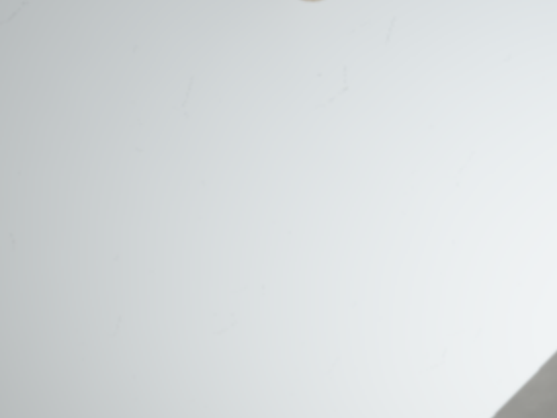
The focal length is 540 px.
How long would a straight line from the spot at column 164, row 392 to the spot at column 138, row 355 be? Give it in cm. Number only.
5.3
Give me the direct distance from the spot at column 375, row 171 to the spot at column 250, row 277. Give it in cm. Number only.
11.5
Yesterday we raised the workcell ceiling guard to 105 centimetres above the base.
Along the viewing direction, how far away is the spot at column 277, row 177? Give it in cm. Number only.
38.4
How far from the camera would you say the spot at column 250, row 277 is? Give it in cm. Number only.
42.1
